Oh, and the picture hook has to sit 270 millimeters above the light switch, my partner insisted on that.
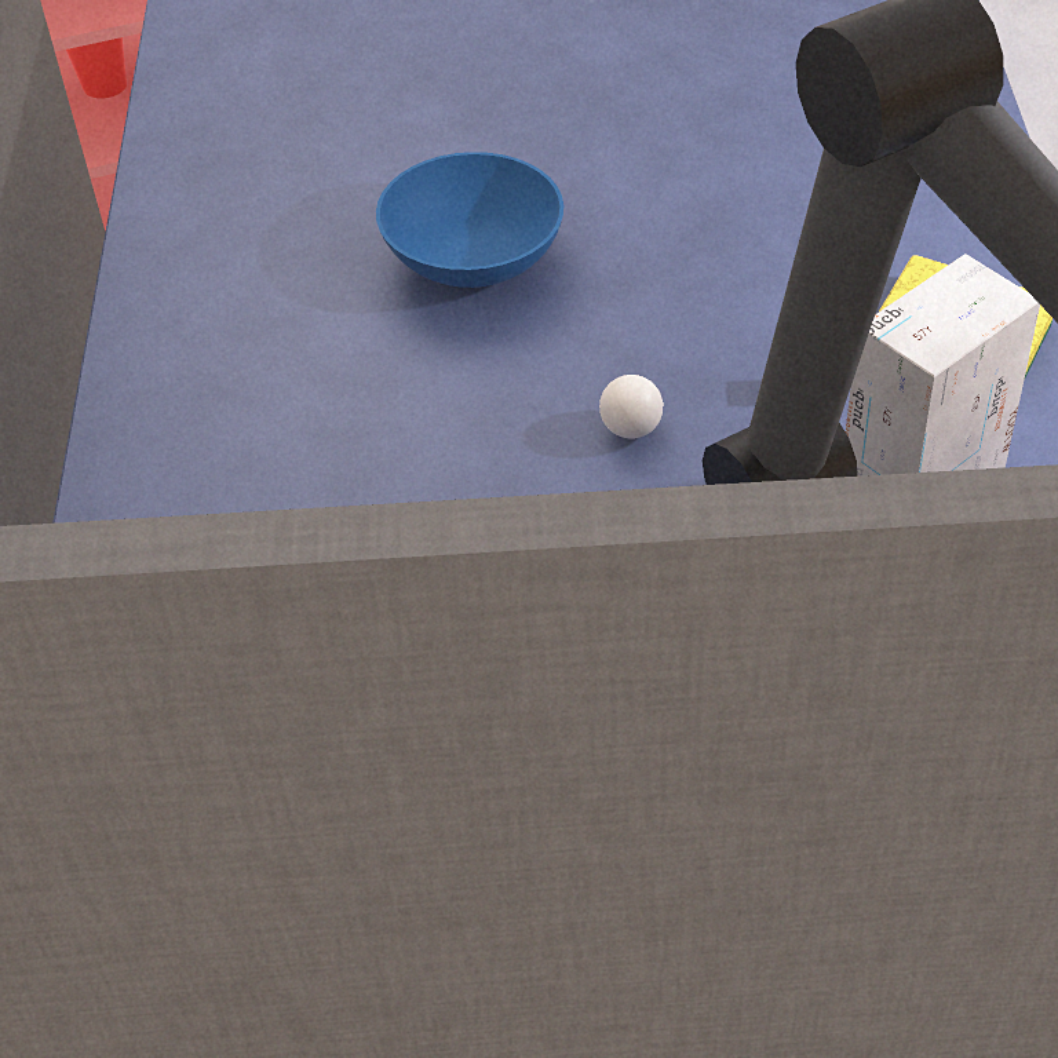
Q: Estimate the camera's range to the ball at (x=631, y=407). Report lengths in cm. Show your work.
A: Physical size ≈ 4.1 cm
Endpoints: (599, 406), (661, 406)
Size in pixels = 661 - 599 = 62 px
Focal length ≈ 1810 px
Distance = focal length * physical size / size in pixels = 1810 * 4.1 / 62 = 119.7 cm
